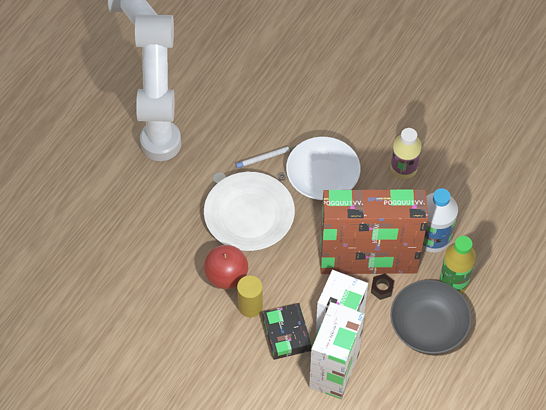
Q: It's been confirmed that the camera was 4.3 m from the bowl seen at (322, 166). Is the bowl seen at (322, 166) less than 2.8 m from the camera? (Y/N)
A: N.
